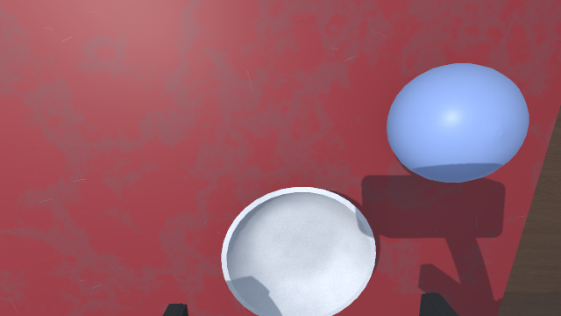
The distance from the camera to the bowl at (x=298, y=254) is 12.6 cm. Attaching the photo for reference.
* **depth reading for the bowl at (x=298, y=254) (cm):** 12.6
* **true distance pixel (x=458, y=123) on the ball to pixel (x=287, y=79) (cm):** 6.4
